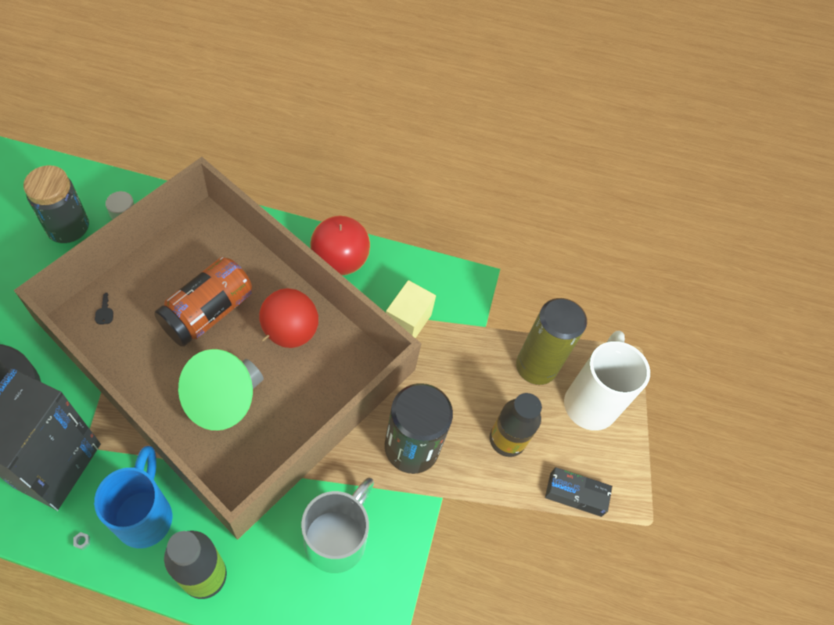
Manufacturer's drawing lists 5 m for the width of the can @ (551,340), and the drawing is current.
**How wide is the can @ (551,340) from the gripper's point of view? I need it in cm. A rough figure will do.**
About 5 centimeters, going by the photo. Is 5 m a typo?

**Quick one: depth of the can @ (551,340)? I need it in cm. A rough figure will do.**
87 centimeters or so.

